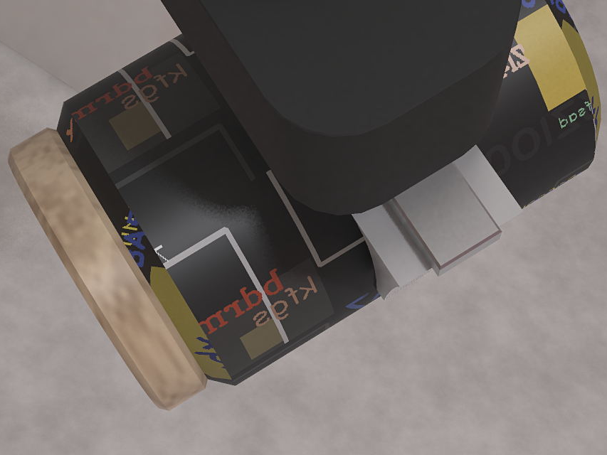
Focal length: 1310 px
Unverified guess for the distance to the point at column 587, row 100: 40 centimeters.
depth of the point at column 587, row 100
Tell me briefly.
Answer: Approximately 32.7 centimeters.
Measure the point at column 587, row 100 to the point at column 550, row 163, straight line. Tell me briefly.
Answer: ~1.9 centimeters
